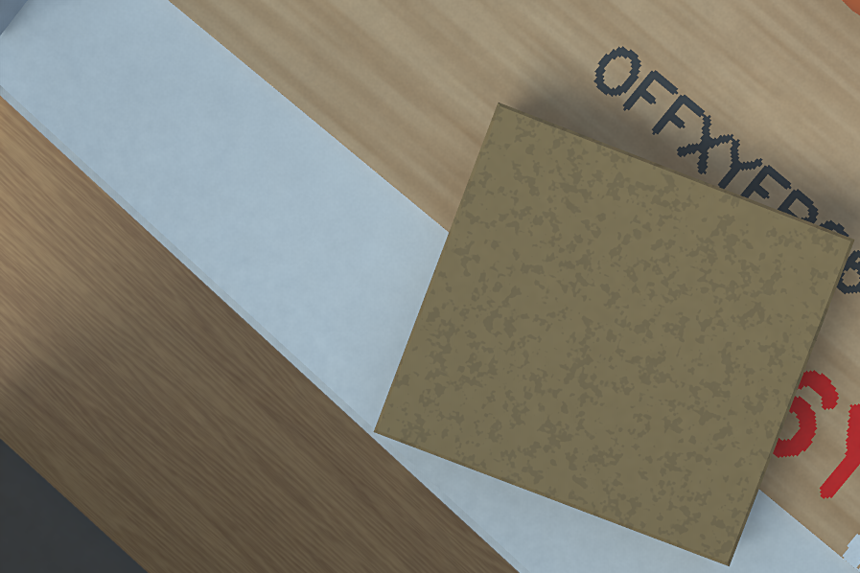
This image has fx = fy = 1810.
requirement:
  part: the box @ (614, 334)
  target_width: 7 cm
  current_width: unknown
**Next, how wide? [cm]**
Width-wise, the box @ (614, 334) comes in at 8.6 centimetres.

